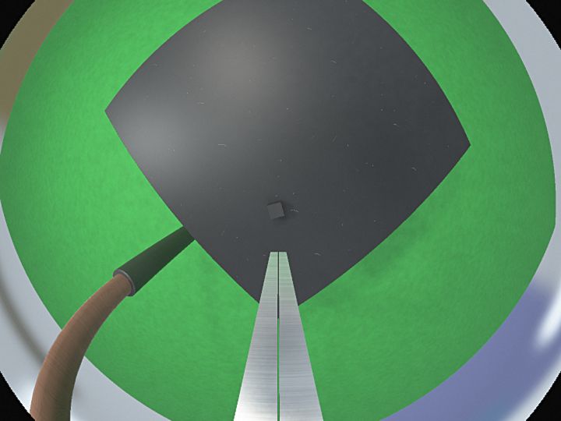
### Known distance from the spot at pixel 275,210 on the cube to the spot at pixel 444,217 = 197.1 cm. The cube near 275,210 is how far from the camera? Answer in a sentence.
It's 48.9 cm away.

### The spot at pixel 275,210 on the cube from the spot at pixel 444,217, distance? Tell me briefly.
According to the information above, 197.1 cm.

